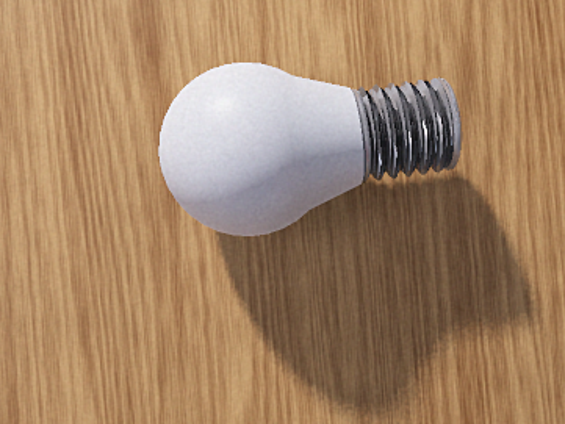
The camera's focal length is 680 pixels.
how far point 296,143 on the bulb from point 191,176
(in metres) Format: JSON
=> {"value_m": 0.026}
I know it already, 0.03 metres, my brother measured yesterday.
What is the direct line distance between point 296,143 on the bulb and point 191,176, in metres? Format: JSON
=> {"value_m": 0.03}
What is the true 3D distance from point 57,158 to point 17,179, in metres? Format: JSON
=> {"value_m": 0.014}
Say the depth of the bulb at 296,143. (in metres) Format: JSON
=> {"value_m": 0.185}
